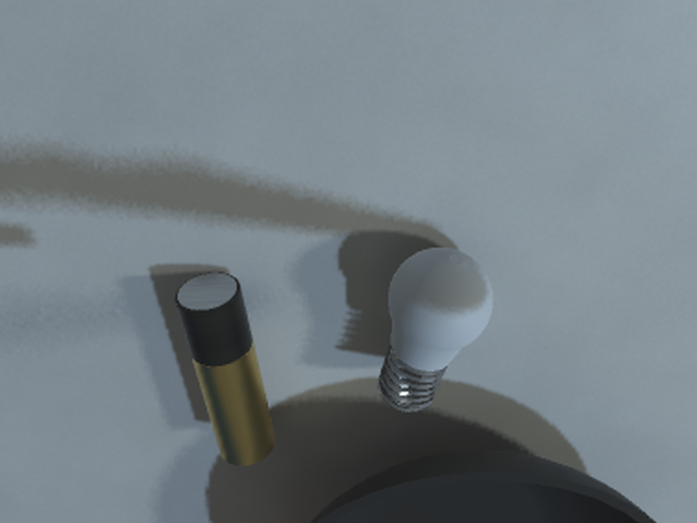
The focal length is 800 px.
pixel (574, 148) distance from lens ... 159 mm
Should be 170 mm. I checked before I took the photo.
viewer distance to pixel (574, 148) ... 170 mm
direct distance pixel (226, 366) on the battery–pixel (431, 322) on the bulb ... 53 mm
